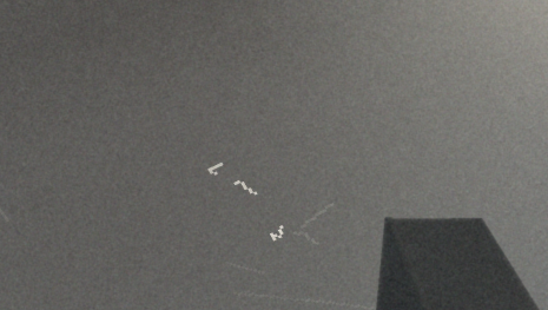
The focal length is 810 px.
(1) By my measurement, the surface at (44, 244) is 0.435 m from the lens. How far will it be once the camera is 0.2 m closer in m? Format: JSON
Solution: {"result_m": 0.235}
